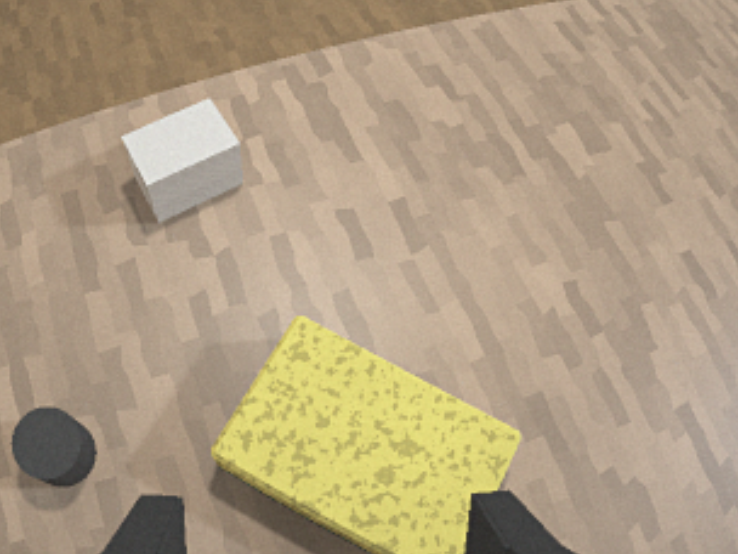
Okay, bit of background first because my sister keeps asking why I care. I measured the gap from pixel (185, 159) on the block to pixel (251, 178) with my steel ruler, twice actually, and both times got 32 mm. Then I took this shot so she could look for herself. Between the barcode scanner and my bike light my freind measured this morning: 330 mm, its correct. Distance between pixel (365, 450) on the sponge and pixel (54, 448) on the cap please 86 mm.
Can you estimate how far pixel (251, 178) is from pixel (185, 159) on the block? 32 mm.
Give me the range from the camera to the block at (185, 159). 197 mm.
